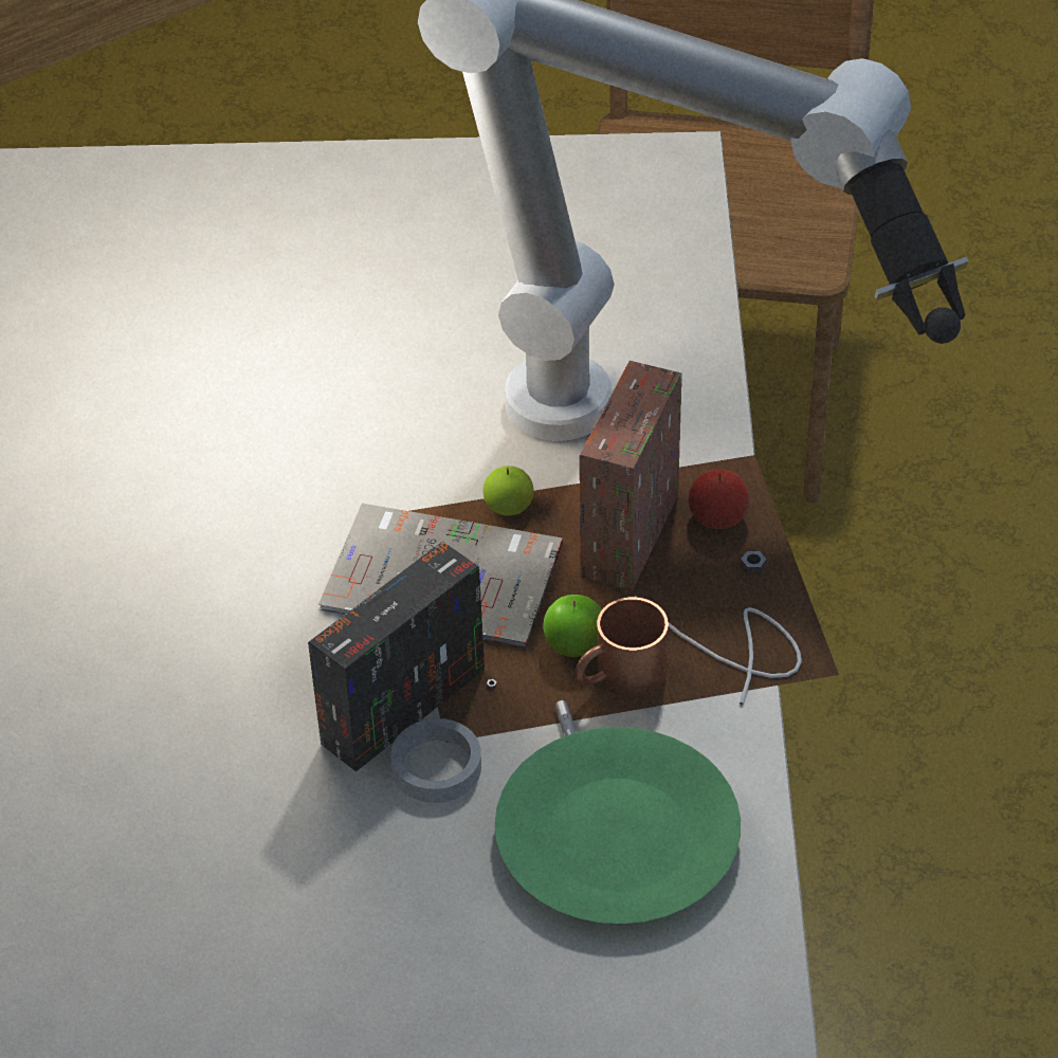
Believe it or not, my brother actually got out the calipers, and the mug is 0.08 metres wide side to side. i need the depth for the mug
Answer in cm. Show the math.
Actual size = 8.0 cm (given)
Opposite edges: (598, 636), (667, 658)
Size in the image = sqrt((667 - 598)^2 + (658 - 636)^2) = 72 px
Focal length: about 2560 px
Distance from the camera = focal length * actual size / size in the image = 2560 * 8.0 / 72 = 284.4 cm
